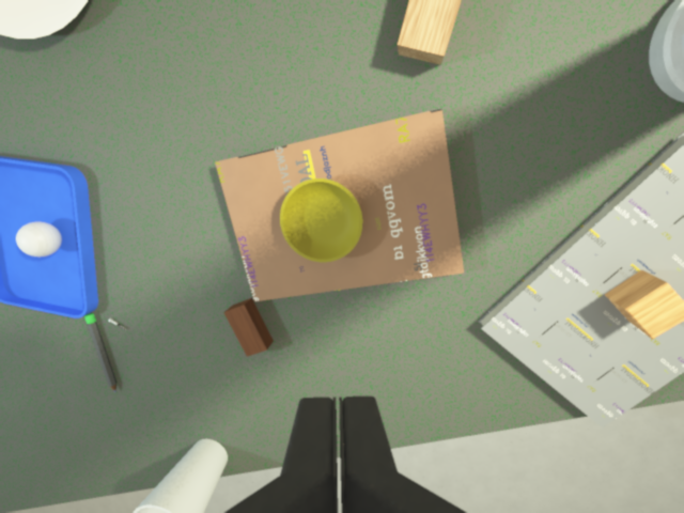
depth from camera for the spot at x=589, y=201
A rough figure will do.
32cm
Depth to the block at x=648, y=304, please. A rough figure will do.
29cm
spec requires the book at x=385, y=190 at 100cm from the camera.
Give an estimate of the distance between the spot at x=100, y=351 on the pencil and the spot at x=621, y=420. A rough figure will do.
162cm
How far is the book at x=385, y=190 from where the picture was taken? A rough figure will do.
34cm
